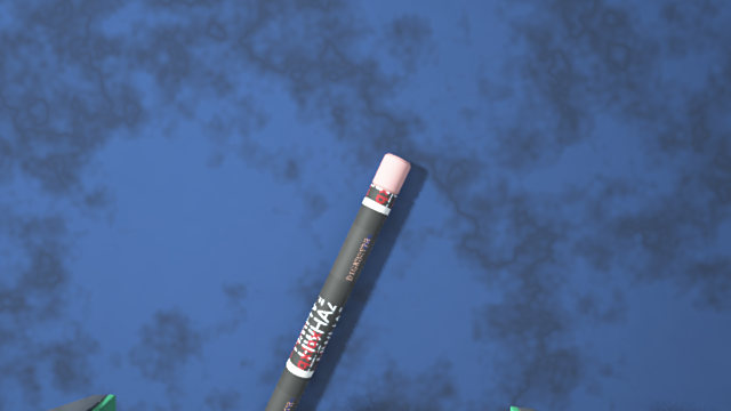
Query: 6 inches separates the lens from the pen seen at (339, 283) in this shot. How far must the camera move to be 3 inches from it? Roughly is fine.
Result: 3 inches
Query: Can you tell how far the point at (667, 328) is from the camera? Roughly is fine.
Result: 6 inches
